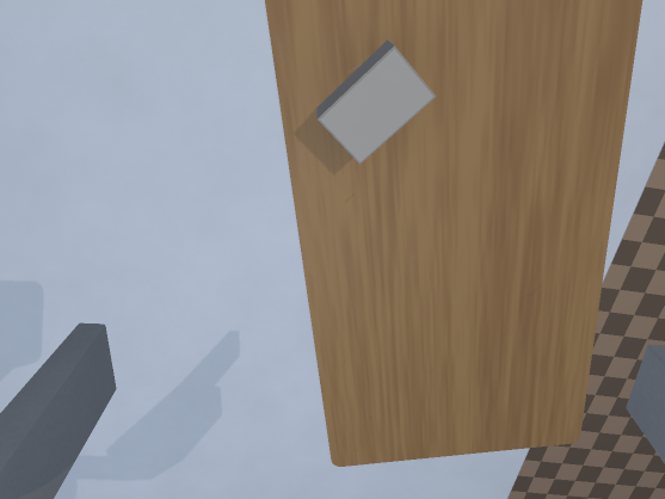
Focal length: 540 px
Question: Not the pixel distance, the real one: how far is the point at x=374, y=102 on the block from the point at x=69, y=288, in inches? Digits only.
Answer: 10

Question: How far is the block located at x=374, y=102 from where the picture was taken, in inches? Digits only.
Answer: 11.8

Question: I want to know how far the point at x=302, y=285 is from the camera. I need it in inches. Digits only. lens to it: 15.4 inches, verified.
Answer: 15.4

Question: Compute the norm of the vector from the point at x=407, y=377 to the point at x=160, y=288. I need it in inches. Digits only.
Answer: 8

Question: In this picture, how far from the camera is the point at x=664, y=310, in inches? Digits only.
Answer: 44.9

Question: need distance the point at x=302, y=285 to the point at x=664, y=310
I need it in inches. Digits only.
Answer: 41.2

